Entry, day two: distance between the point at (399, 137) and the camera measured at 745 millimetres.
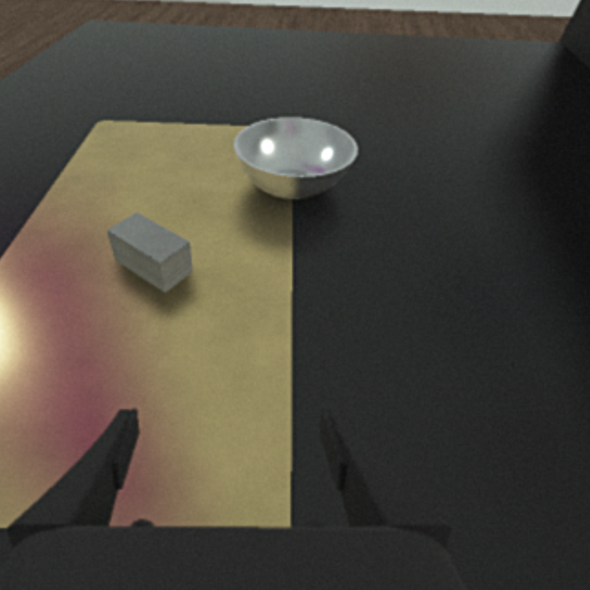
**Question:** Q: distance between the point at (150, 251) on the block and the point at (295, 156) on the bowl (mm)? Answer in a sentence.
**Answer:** From the point at (150, 251) on the block to the point at (295, 156) on the bowl it is 315 millimetres.

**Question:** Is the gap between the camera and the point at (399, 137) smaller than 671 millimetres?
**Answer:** no

